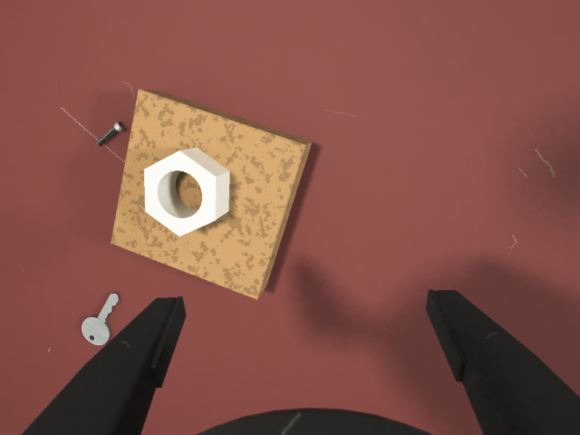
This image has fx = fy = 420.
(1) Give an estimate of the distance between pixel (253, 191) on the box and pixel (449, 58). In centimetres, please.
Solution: ~12.1 cm
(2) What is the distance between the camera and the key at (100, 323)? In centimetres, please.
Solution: Roughly 29.4 cm from the viewpoint.
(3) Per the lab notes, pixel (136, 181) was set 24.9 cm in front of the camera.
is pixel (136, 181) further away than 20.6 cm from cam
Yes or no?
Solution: Yes
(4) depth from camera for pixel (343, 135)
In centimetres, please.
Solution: The camera is 24.2 cm from pixel (343, 135).
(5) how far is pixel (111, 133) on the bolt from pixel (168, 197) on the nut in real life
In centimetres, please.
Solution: Straight line: 6.9 cm.
